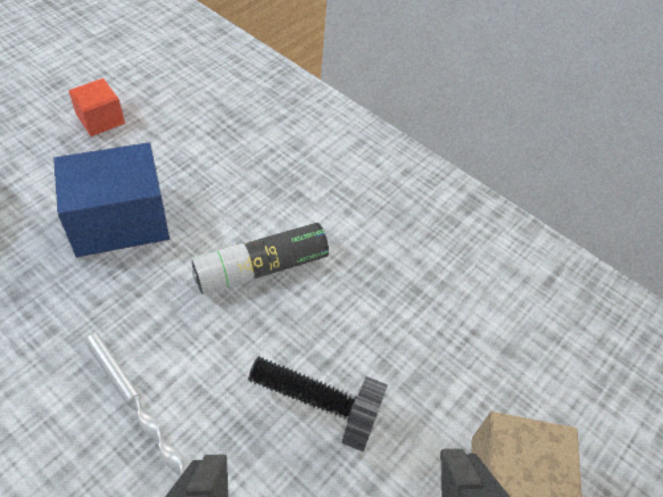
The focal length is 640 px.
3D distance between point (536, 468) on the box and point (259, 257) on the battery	14.9 centimeters.
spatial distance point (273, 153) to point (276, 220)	5 centimeters.
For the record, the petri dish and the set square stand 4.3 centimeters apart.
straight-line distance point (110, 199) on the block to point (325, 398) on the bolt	13.4 centimeters.
